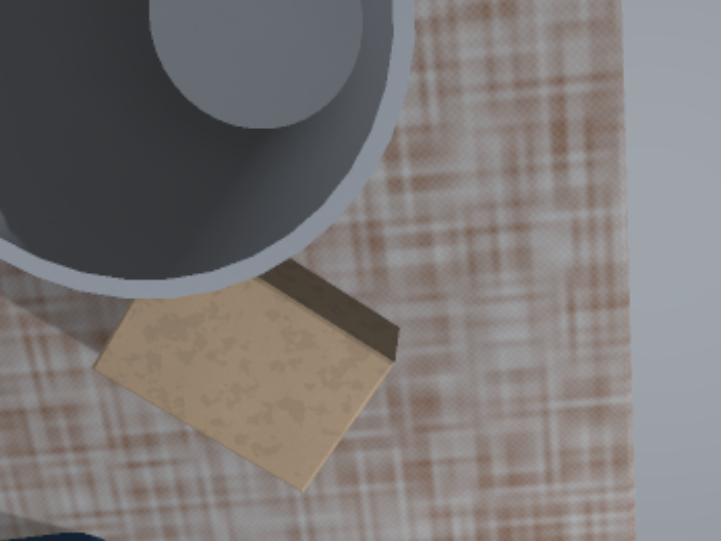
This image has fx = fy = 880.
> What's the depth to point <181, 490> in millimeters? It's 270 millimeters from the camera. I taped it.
270
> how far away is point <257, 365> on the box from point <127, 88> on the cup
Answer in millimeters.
74
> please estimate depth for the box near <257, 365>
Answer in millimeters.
225
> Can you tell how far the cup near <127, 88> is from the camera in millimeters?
211
